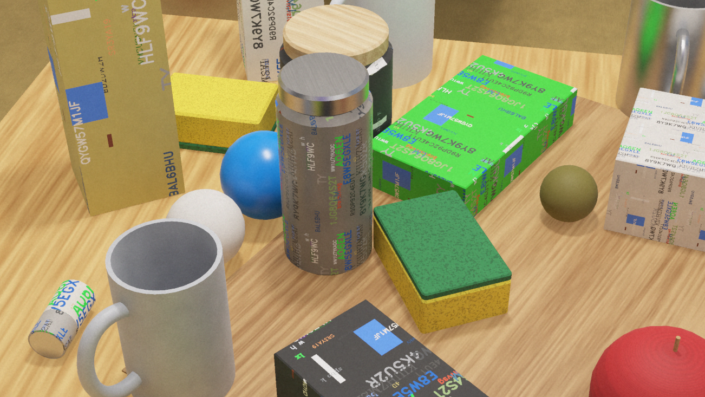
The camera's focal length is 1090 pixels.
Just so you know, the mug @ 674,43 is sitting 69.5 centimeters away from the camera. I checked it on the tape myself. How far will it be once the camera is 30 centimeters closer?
It works out to 39.5 centimeters.

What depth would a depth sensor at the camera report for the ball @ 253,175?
62.5 centimeters from the camera.

